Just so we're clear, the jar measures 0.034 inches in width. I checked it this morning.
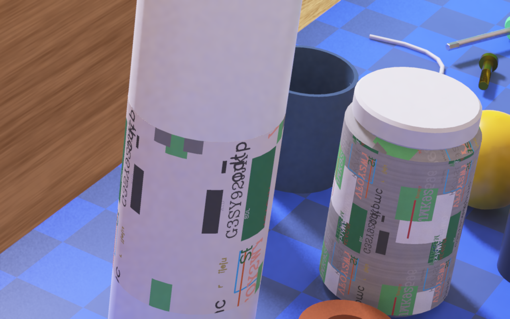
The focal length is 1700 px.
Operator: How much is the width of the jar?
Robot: It looks closer to 3.2 inches, so I'd double-check that 0.034 inches.
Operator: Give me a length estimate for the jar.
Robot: That's around 5.9 inches.
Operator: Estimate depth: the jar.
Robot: That's 39.3 inches.
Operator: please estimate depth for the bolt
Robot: Roughly 52.4 inches.
